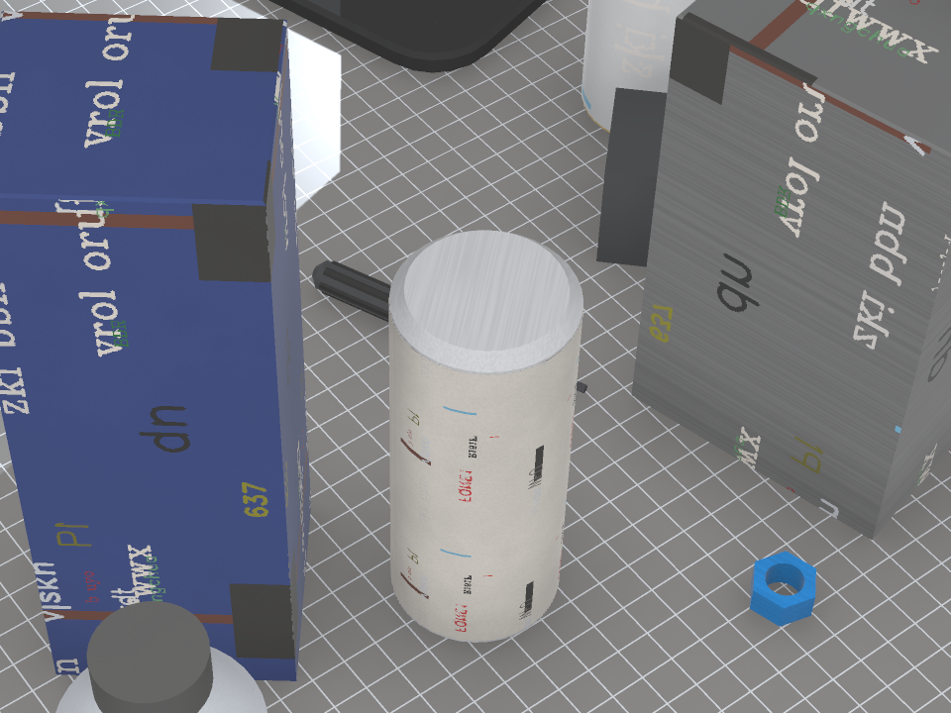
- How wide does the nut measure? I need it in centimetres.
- 2 cm
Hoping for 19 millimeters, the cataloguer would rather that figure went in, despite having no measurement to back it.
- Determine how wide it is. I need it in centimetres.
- 2 cm
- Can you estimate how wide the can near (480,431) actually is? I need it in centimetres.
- 5.2 cm
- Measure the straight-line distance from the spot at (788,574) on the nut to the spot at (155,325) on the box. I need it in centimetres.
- 24.3 cm
